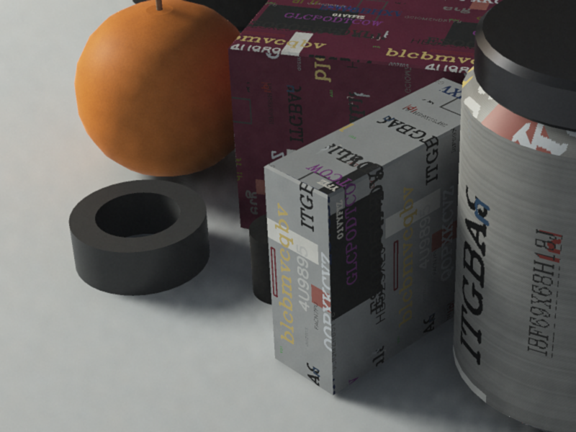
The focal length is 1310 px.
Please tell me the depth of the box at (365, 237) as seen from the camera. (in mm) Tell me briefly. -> Roughly 408mm from the viewpoint.
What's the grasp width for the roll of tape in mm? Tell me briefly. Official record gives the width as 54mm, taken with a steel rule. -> 54mm
